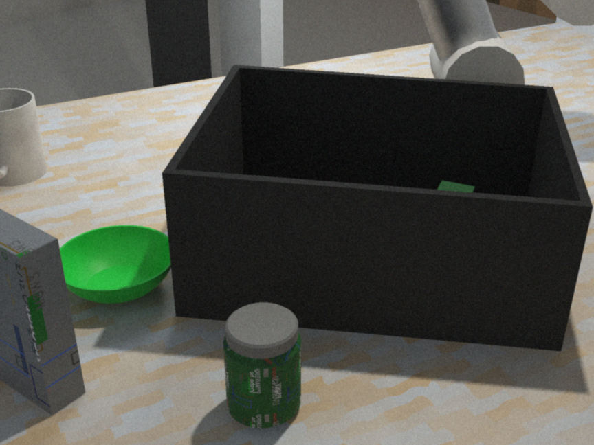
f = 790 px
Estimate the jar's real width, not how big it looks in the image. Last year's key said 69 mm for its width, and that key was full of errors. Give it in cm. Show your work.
Distance from the camera: about 67.7 cm
Opposite edges: (224, 365), (300, 365)
Apparent size = 300 - 224 = 76 px
True size = distance from the camera * apparent size / focal length = 67.7 * 76 / 790 = 6.5 cm
